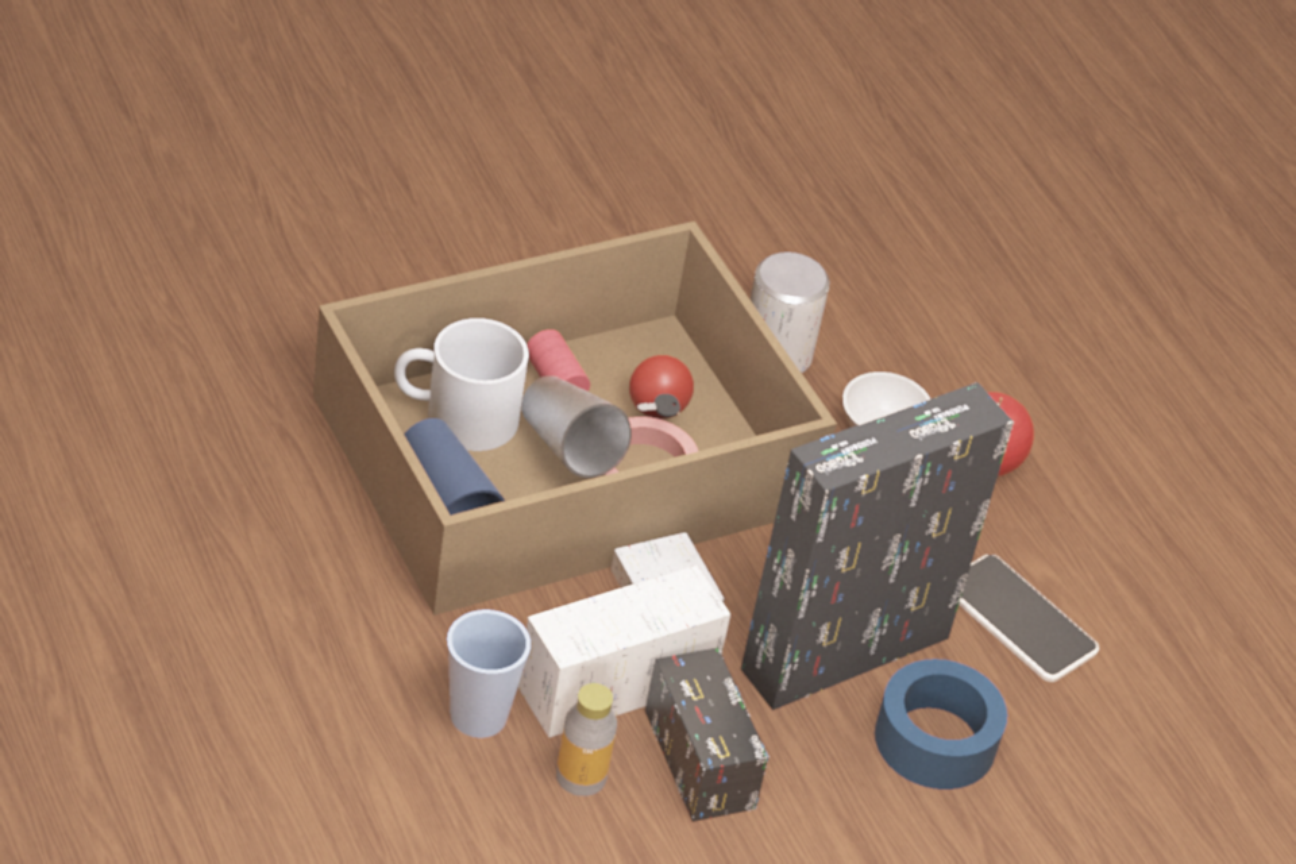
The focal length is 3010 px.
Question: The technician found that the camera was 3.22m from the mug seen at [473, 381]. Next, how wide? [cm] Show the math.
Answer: Distance from the camera = 322.0 cm (from the question)
Edges: (434, 418), (517, 335)
Size in pixels = √((517 - 434)² + (418 - 335)²) = 117 px
True size = distance from the camera × size in pixels / focal length = 322.0 × 117 / 3010 = 12.5 cm
